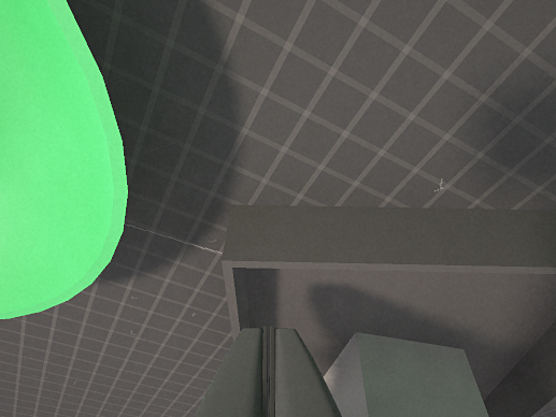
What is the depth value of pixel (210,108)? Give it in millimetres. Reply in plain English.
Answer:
Depth: 106 mm.
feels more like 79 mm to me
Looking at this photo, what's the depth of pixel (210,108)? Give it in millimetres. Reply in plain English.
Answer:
About 106 mm.
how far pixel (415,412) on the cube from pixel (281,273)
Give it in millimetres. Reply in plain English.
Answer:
About 80 mm.
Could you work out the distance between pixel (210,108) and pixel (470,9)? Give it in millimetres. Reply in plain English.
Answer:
Estimated: 69 mm.
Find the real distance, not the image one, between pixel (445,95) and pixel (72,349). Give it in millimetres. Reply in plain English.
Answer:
Looks like 212 mm.
